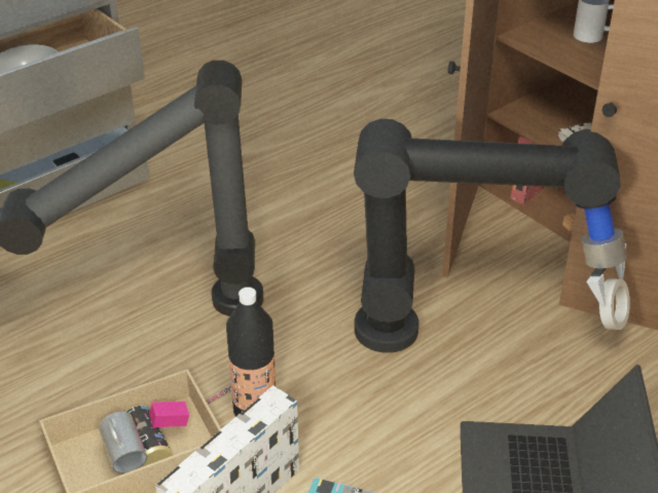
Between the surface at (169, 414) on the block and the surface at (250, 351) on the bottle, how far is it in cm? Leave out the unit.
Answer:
20
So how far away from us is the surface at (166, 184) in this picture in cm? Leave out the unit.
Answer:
272
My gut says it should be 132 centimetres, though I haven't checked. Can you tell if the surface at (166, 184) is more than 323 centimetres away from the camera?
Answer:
no
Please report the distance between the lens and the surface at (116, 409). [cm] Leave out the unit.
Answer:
206
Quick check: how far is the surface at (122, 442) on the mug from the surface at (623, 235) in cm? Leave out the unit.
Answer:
105
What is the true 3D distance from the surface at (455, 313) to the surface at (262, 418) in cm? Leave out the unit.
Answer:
65
